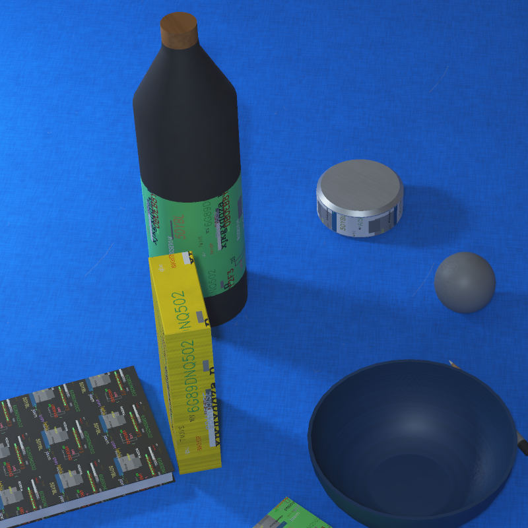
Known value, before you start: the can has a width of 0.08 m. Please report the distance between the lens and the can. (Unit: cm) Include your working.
Physical span = 8.0 cm (as stated)
Opposite edges: (317, 198), (402, 198)
Apparent span = 402 − 317 = 85 px
Focal length ≈ 1680 px
Depth = focal length × physical span ÷ apparent span = 1680 × 8.0 ÷ 85 = 158.1 cm
